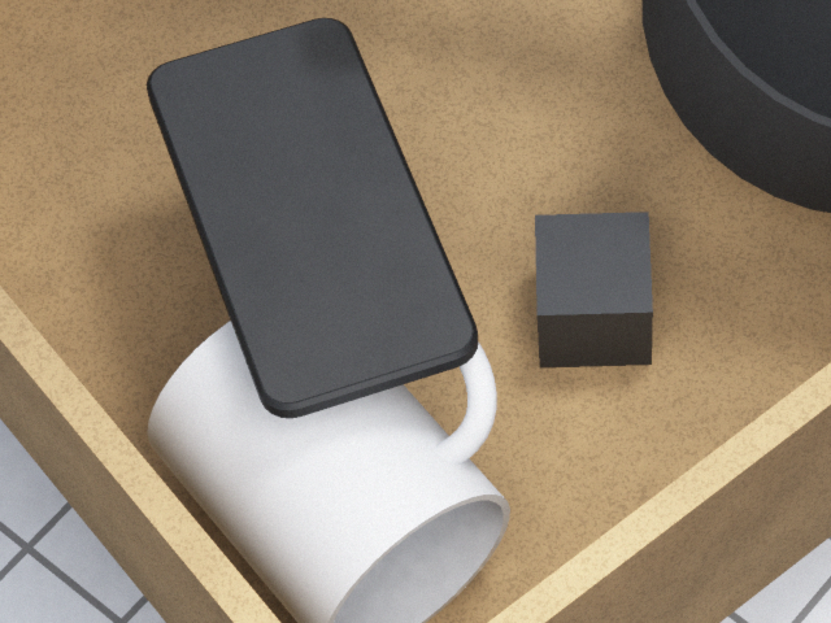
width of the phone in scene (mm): 76
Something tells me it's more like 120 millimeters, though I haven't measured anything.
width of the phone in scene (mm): 76
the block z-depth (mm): 1094
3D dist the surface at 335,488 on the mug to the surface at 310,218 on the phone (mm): 96
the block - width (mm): 41
